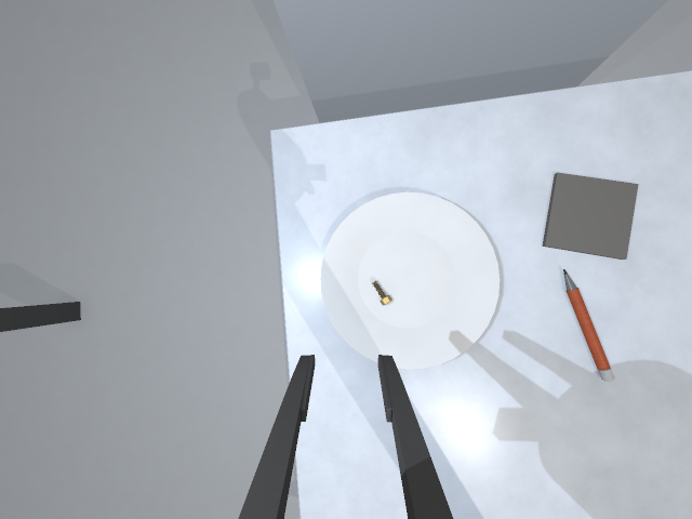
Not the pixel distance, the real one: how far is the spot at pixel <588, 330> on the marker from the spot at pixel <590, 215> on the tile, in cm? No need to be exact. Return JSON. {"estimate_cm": 13}
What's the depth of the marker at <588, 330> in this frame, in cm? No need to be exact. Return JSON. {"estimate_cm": 35}
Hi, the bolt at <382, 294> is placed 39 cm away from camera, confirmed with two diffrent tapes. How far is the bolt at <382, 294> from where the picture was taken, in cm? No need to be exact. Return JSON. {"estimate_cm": 39}
